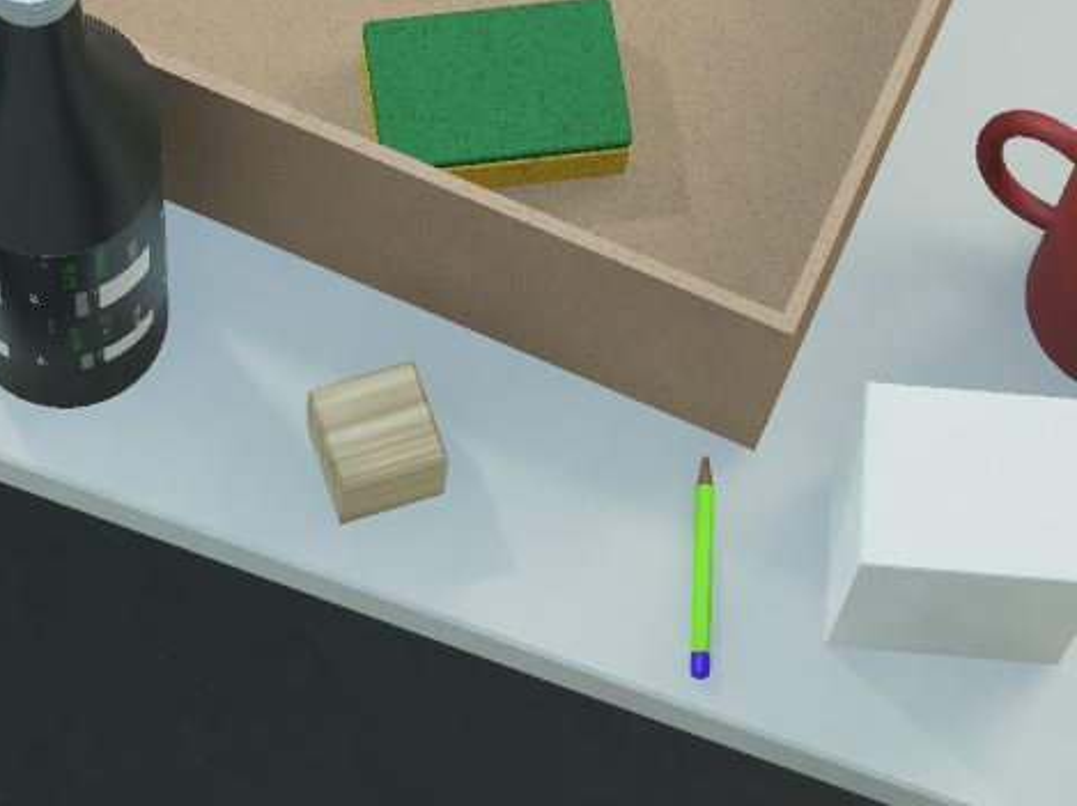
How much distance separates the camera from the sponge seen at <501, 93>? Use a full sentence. The z-distance from the camera to the sponge seen at <501, 93> is 1.6 meters.
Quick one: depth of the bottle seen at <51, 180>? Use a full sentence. Relative to the camera, the bottle seen at <51, 180> sits at a depth of 1.41 meters.
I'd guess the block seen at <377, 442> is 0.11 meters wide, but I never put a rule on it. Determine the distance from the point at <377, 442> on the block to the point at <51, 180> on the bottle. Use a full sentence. The vector from the point at <377, 442> on the block to the point at <51, 180> on the bottle has a length of 0.2 meters.
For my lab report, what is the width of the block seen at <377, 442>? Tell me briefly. In reality, the block seen at <377, 442> is 0.04 meters wide.
